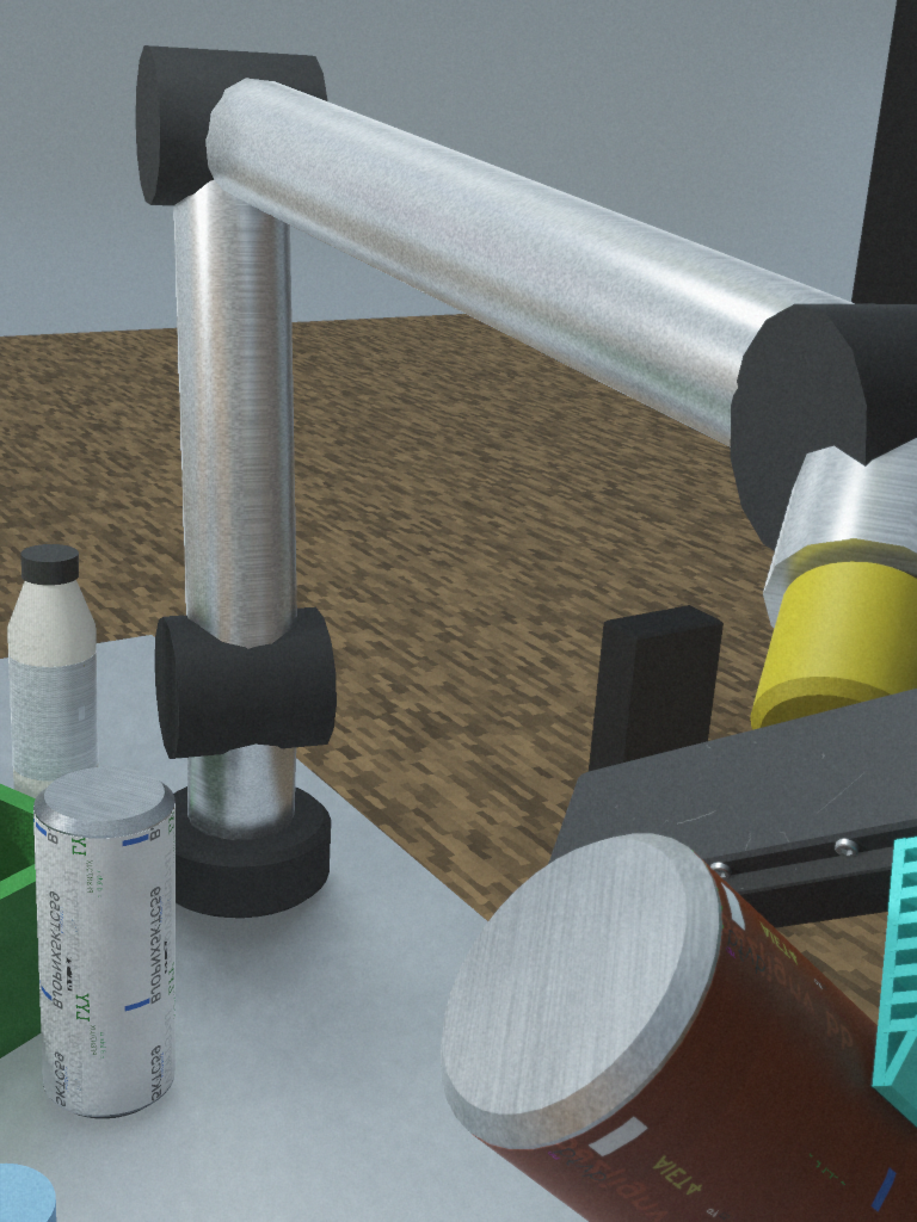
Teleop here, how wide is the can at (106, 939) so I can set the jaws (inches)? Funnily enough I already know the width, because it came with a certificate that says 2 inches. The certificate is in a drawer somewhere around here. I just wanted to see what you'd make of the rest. The span of the can at (106, 939) from edge to edge is 2 inches.
